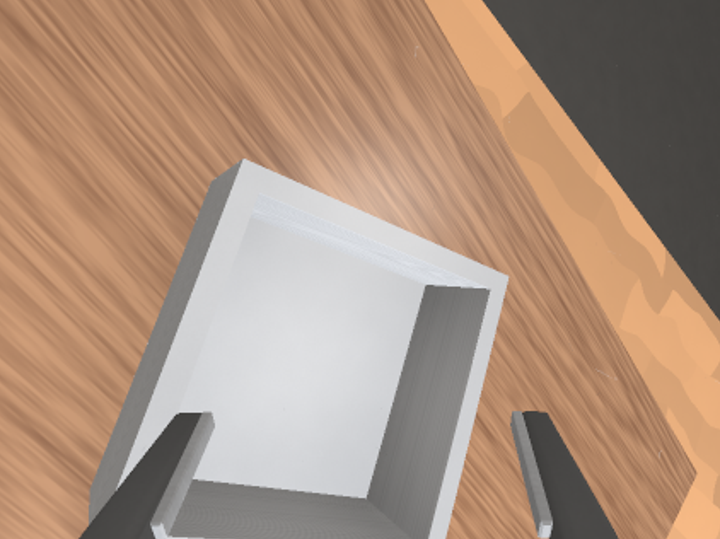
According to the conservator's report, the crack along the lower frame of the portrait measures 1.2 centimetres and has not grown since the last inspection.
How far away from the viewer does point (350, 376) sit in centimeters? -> approx. 21 centimetres
